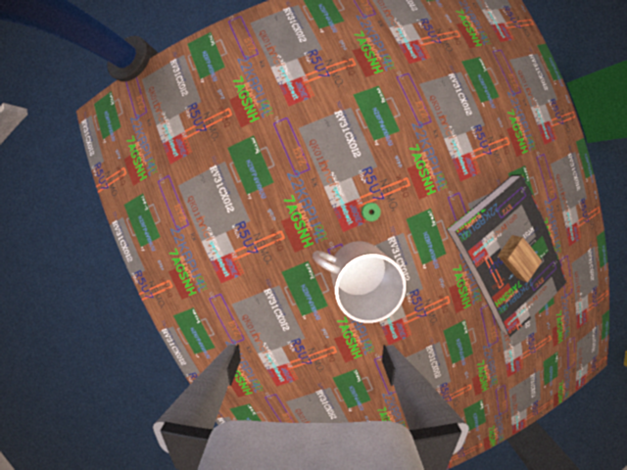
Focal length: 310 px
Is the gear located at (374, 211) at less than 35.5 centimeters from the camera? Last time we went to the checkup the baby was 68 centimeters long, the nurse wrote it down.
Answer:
No
